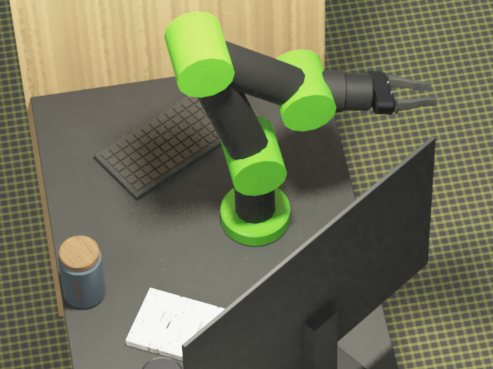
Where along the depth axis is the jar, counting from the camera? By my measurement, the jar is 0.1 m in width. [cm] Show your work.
Real size ≈ 10.0 cm (your figure)
Endpoints: (60, 274), (102, 268)
Size in the image = √((102 - 60)² + (274 - 268)²) = 42 px
Focal length ≈ 2390 px
Depth = focal length × real size / size in the image = 2390 × 10.0 / 42 = 569.0 cm
